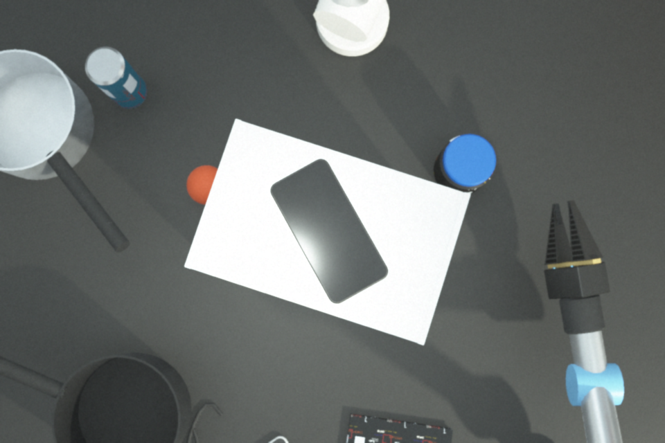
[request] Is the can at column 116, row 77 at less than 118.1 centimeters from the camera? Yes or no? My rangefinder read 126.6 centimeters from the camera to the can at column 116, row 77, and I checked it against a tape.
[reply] No
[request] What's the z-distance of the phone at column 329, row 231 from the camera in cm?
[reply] 101.9 centimeters
